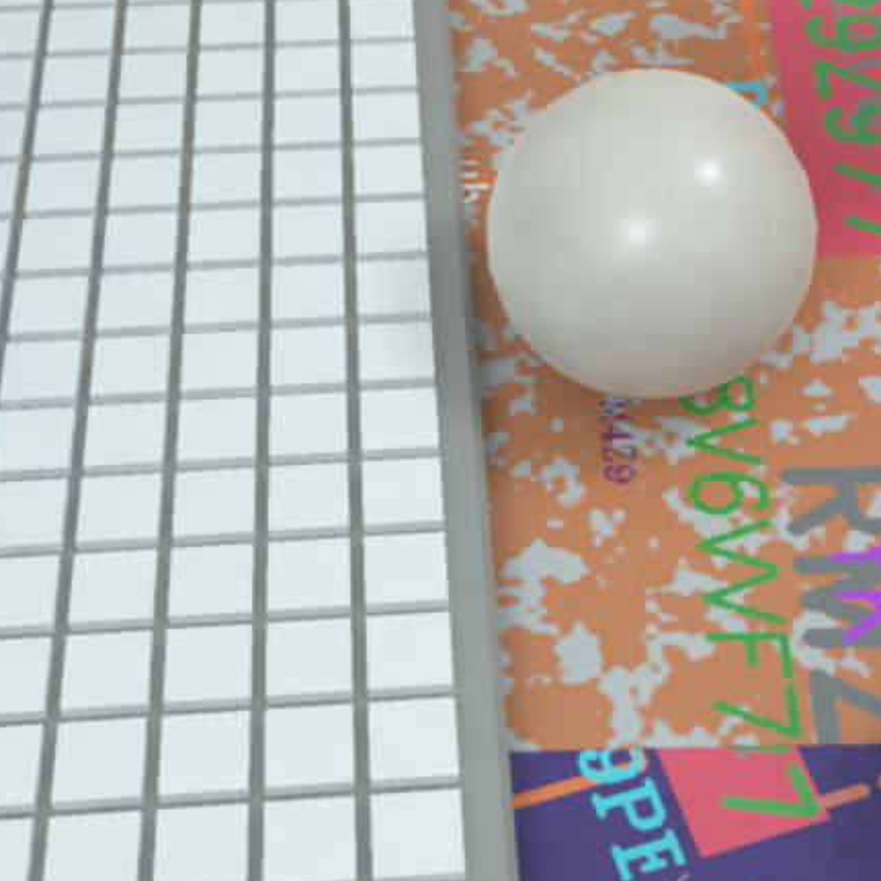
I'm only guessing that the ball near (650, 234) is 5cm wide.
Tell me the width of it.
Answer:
roughly 7cm
